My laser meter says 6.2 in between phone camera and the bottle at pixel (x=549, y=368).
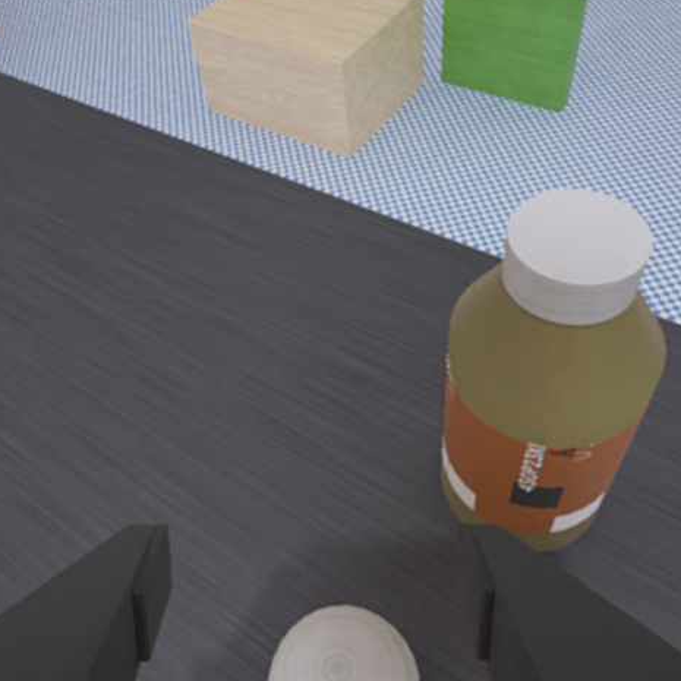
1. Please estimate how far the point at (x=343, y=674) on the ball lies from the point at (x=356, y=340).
About 5.5 in.
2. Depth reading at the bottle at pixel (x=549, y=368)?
6.2 in.
